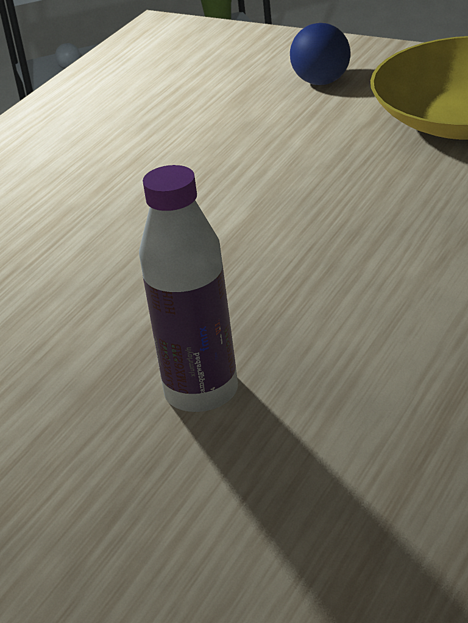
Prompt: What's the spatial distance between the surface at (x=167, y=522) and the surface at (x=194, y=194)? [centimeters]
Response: 18.9

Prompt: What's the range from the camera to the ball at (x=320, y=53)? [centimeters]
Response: 107.9

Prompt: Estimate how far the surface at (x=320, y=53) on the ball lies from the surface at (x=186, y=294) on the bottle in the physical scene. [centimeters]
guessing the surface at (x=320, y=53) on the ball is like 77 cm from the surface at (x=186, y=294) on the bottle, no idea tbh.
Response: 45.3

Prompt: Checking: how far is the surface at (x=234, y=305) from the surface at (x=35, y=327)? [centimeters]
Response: 14.3

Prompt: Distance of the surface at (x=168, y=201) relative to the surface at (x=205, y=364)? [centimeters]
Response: 11.4

